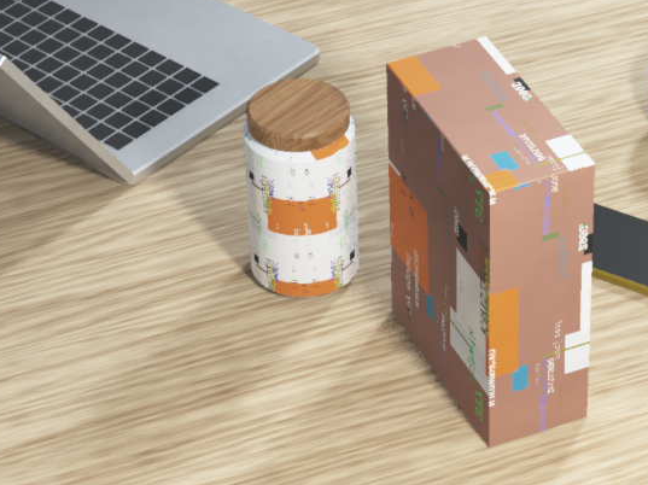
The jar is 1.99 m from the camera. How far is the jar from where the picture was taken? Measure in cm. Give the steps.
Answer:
Distance from the camera ≈ 199.0 cm (given)
So the depth is 199.0 cm.
